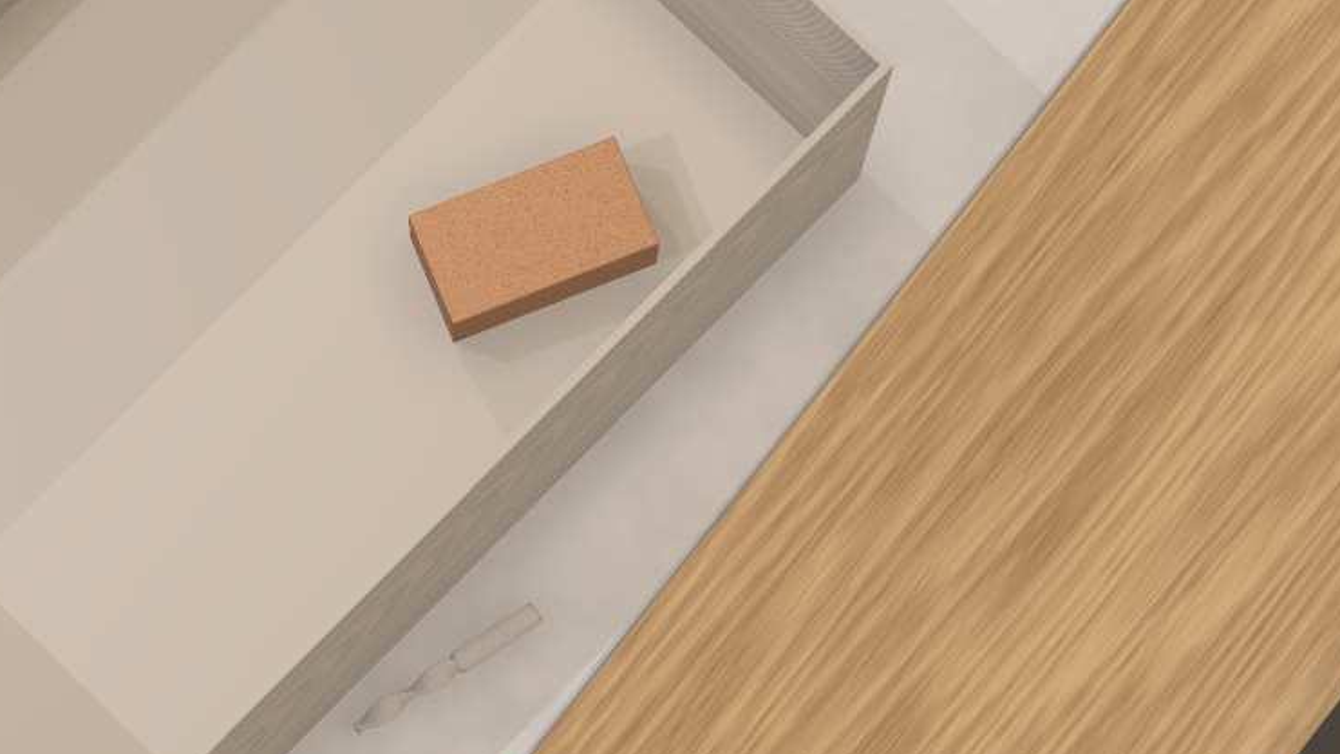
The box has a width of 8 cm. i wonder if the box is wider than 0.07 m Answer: Yes
